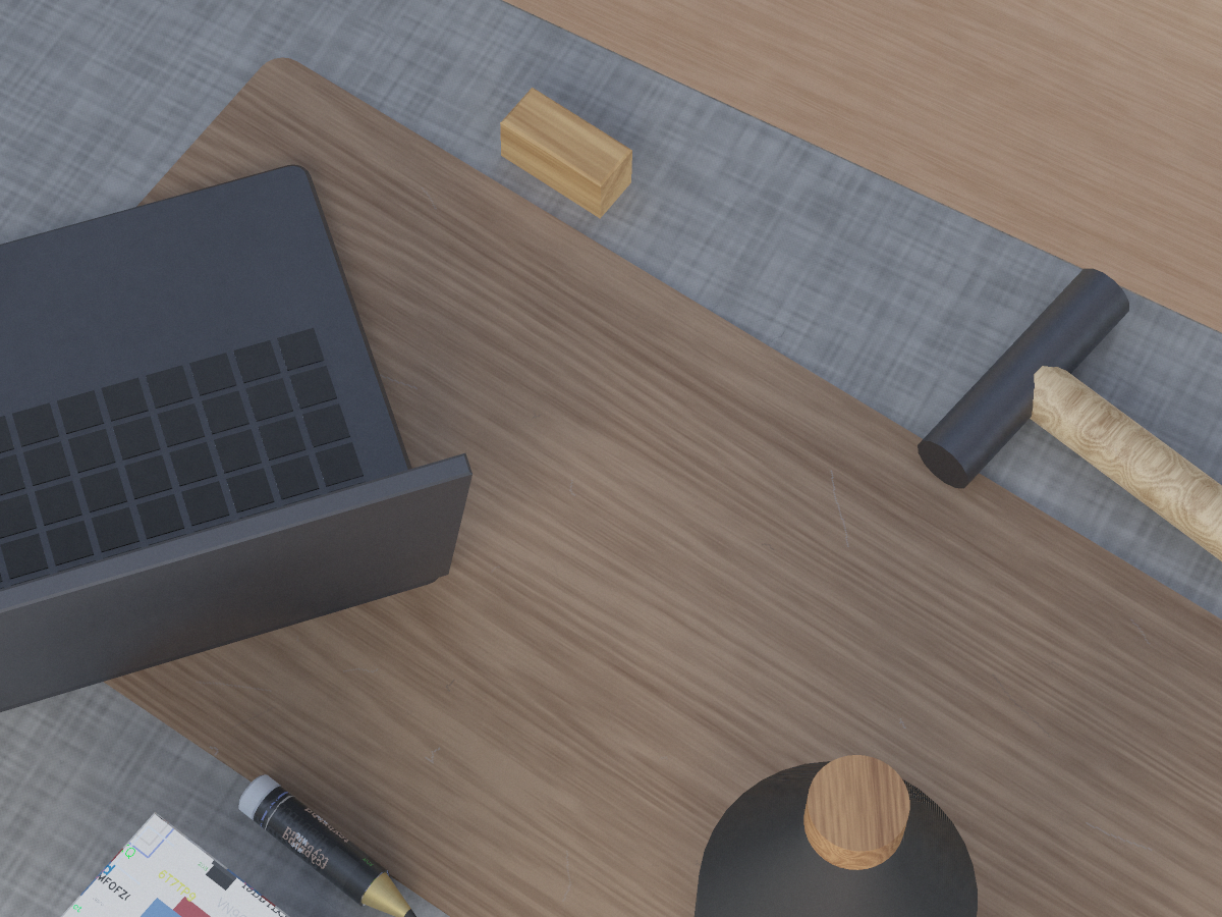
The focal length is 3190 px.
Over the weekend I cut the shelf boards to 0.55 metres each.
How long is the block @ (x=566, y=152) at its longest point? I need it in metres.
0.06 metres
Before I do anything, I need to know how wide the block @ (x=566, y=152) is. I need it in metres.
0.03 metres
